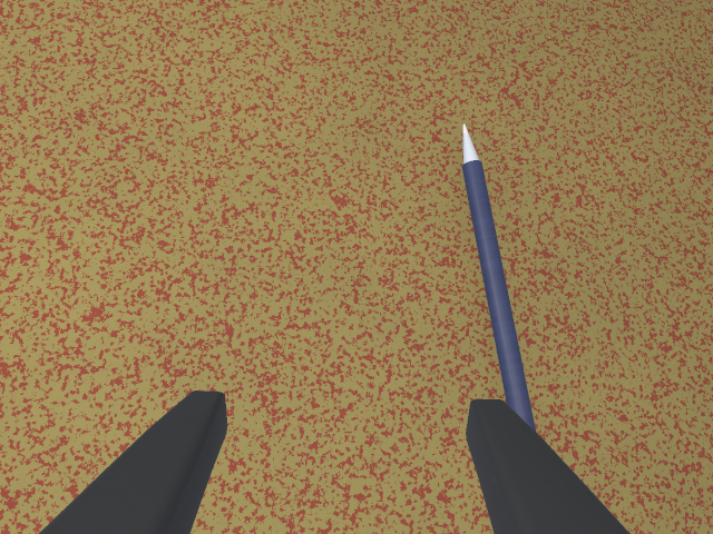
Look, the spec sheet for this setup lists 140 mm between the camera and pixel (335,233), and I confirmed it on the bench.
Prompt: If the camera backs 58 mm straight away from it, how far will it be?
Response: 198 mm

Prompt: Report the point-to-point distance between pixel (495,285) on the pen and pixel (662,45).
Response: around 121 mm

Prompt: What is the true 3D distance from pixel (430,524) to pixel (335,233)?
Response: around 80 mm

